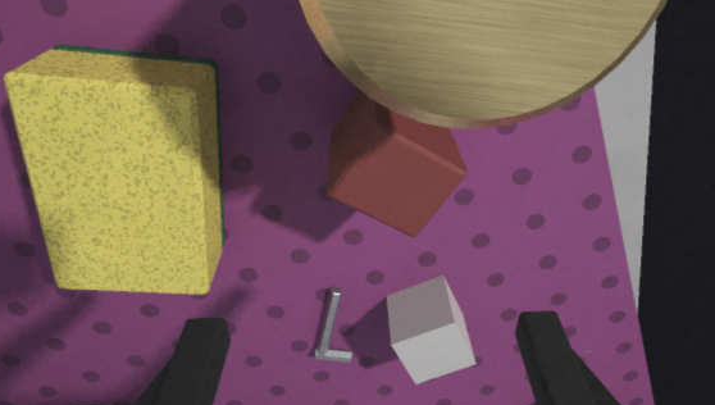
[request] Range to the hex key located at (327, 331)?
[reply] approximately 11.1 inches
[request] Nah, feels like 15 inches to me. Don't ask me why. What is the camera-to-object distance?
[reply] approximately 11.1 inches
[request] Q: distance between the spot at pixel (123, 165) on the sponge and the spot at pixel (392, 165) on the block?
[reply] approximately 3.9 inches
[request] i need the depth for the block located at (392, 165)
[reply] approximately 6.7 inches
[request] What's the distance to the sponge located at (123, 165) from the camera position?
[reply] approximately 7.4 inches
